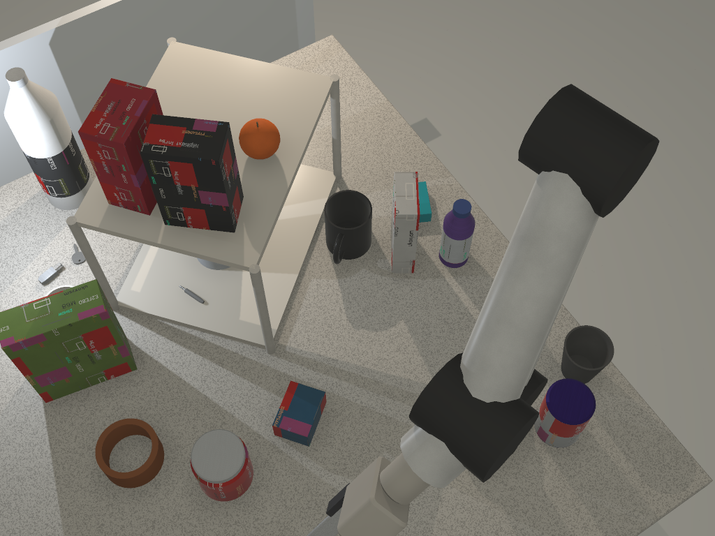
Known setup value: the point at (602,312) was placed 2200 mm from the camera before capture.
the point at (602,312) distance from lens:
2200 mm
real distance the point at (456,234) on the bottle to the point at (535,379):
347 mm
